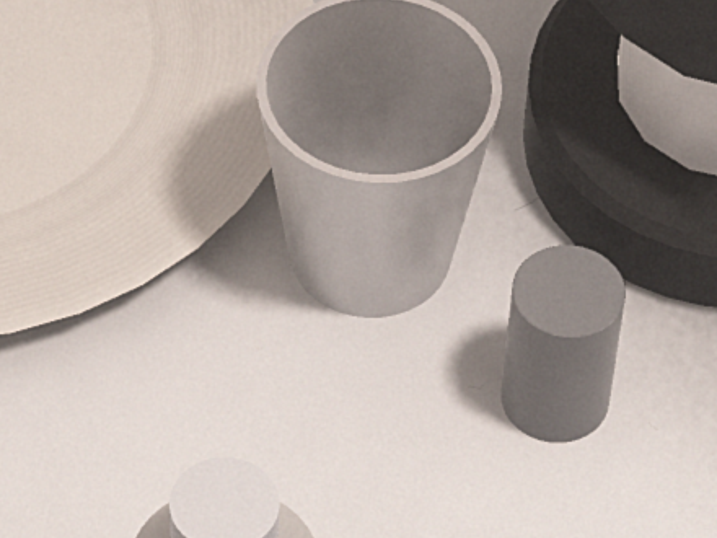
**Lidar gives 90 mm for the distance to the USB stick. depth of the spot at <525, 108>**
1207 mm.

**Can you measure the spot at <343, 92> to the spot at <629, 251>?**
104 mm.

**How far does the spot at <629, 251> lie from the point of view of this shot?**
1165 mm.

